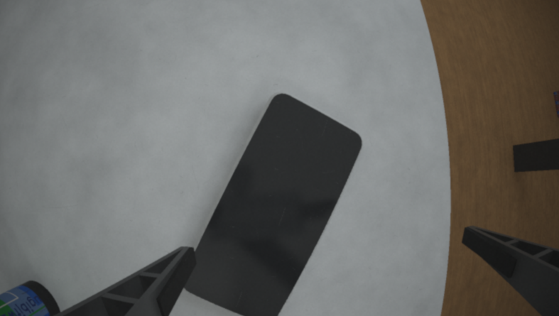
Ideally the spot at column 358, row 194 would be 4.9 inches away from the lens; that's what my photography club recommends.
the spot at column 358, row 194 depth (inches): 7.2
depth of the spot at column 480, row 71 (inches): 44.3
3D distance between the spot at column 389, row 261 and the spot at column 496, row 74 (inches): 65.1
